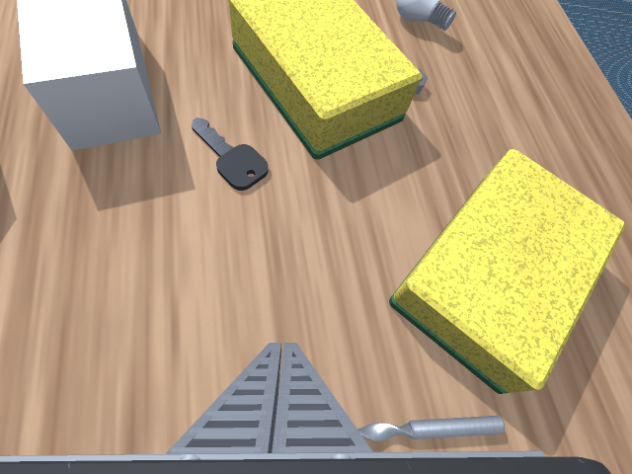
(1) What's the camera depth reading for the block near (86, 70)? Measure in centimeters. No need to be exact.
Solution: about 15 cm
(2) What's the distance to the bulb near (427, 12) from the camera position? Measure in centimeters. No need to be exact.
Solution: about 23 cm
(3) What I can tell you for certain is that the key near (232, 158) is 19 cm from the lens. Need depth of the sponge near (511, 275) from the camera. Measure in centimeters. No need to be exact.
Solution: about 15 cm
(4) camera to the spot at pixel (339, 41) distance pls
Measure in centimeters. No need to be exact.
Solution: about 19 cm
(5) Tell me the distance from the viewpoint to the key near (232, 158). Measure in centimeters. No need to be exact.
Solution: 19 cm
